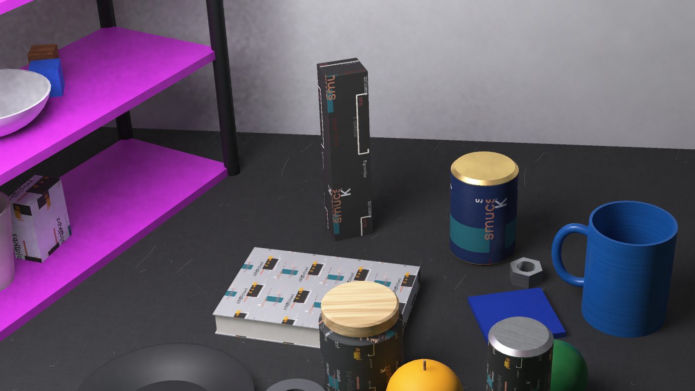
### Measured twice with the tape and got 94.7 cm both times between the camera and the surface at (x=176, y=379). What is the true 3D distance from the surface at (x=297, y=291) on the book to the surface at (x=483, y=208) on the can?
around 19.9 cm

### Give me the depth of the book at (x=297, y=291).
around 102.3 cm

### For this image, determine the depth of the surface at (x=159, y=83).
around 112.4 cm

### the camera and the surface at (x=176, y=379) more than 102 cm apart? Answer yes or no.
no

